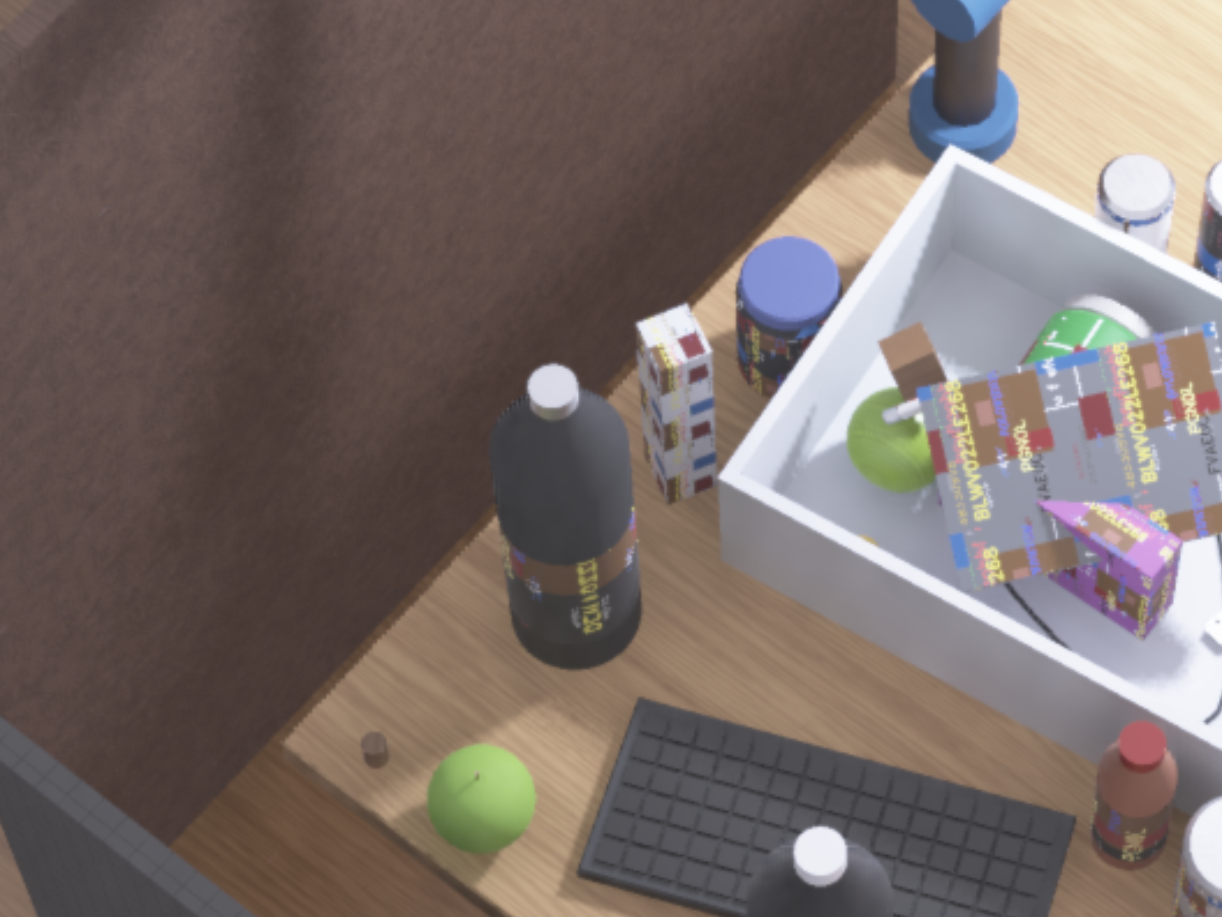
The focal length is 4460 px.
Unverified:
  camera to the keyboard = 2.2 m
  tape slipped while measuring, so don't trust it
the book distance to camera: 2.94 m
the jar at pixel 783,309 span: 0.1 m
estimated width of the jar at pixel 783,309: 0.06 m
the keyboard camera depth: 2.92 m
